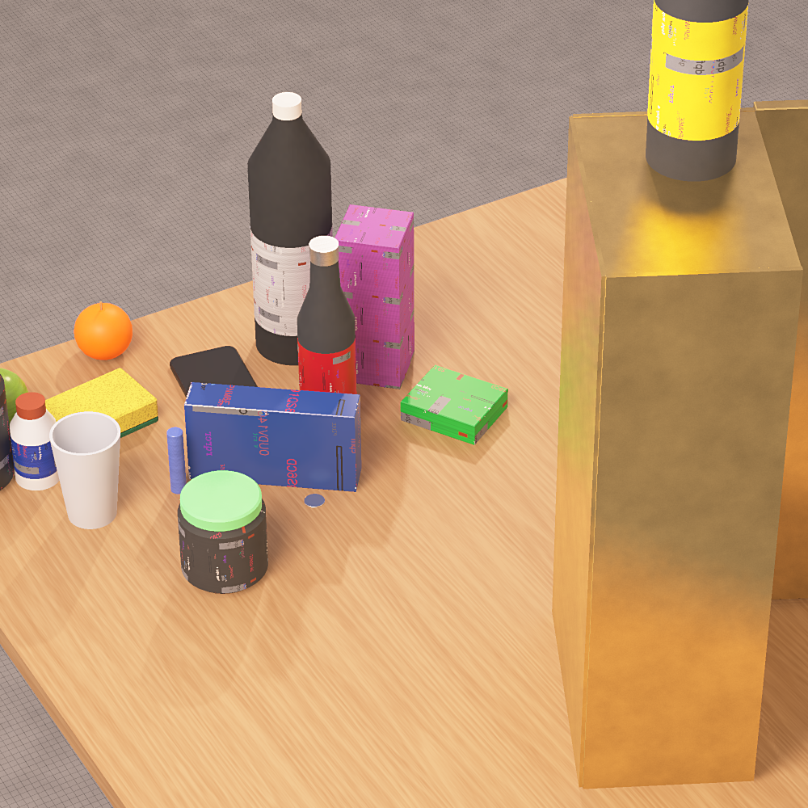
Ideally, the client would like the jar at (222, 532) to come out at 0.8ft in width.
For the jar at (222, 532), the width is 0.3ft.
